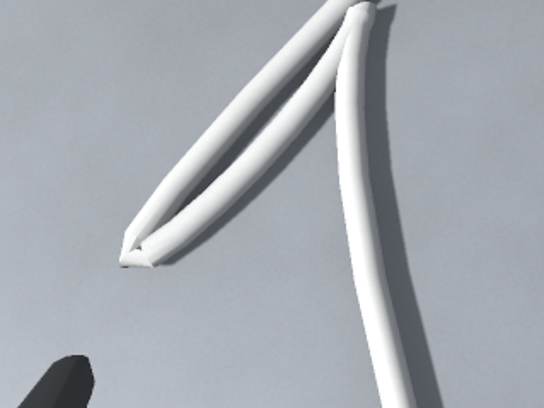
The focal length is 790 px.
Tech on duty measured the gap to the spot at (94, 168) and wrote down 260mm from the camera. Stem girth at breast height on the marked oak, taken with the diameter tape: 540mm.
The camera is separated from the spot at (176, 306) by 237mm.
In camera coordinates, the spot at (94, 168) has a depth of 260mm.
